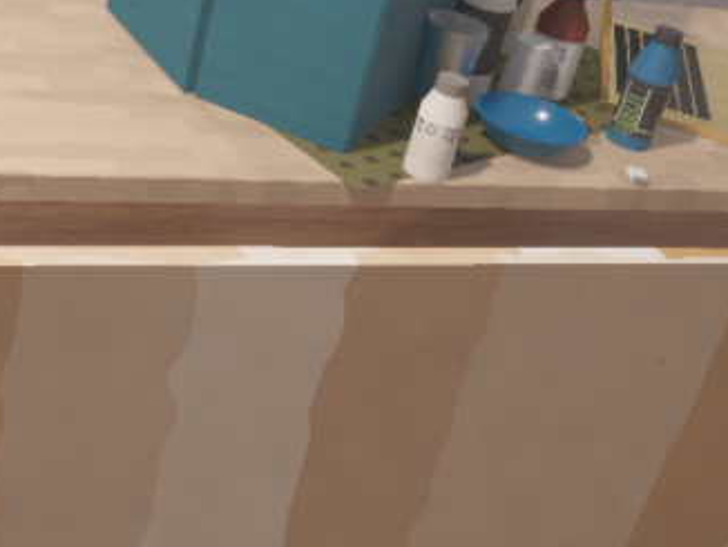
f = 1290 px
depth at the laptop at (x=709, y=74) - 167.9 cm
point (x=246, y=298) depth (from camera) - 82.7 cm
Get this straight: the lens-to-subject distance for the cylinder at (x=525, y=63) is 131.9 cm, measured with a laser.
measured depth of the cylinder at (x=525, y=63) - 131.9 cm
